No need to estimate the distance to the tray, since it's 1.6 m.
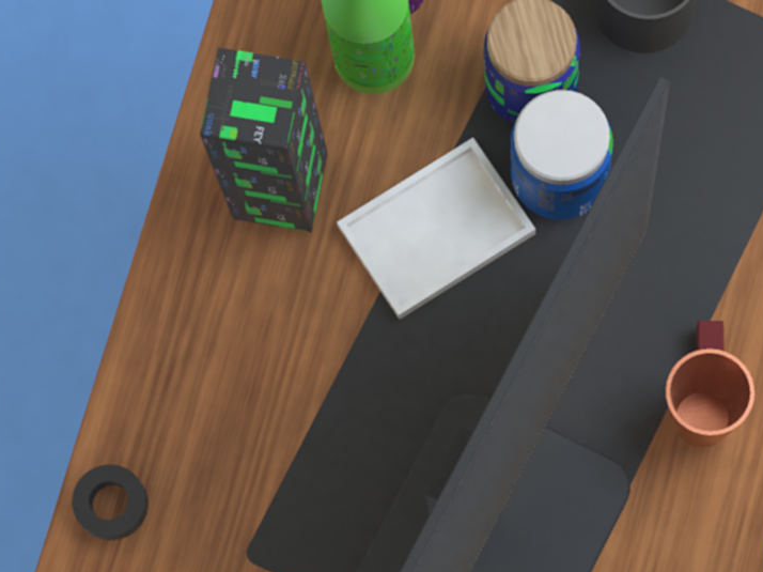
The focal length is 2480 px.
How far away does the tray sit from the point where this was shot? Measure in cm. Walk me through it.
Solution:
Distance = 160.0 cm (given)
There's nothing to calculate: the depth is 160.0 cm.
